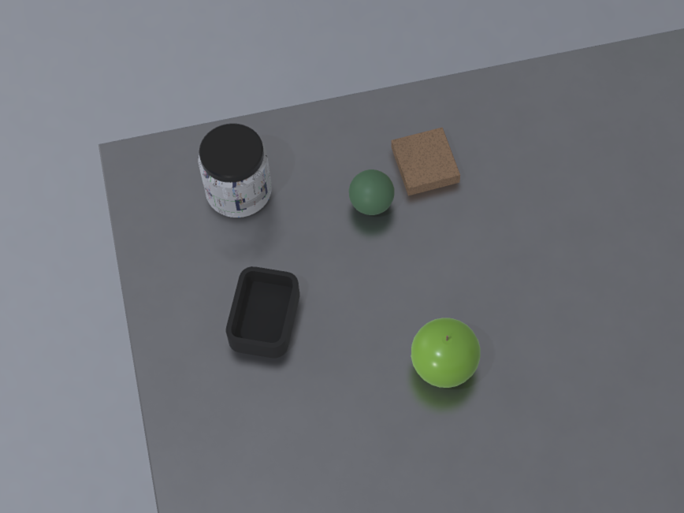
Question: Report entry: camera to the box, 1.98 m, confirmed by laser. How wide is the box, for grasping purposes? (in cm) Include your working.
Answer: Distance = 198.0 cm (from the question)
Edges: (399, 168), (452, 154)
Apparent size = √((452 - 399)² + (168 - 154)²) = 55 px
Focal length ≈ 1370 px
Actual size = distance × apparent size / focal length = 198.0 × 55 / 1370 = 7.9 cm
